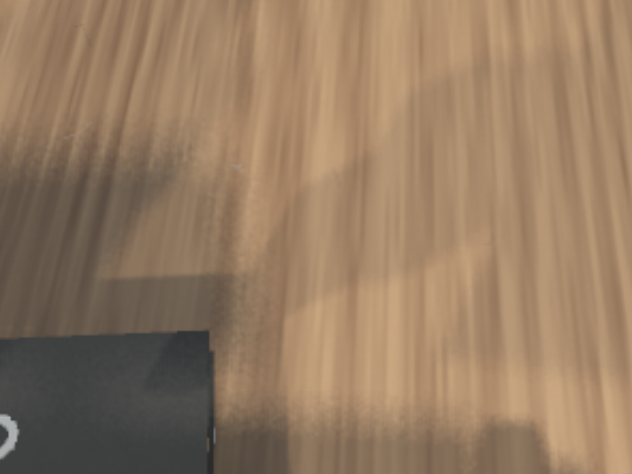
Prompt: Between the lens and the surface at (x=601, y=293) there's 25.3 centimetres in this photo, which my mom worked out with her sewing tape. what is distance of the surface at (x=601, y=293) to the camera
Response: 25.3 centimetres.

